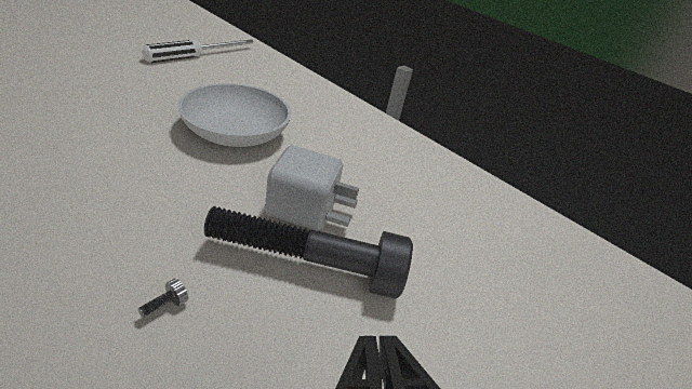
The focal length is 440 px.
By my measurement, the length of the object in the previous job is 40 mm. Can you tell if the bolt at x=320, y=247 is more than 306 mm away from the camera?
No.
